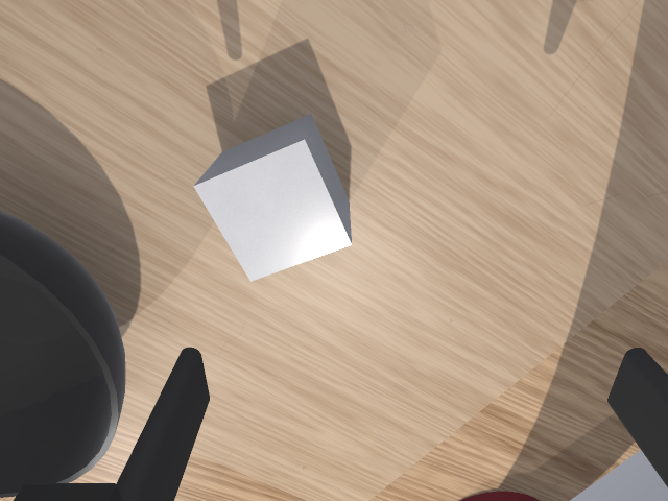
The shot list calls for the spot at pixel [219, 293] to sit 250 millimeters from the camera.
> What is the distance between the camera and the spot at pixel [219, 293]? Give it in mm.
241 millimeters
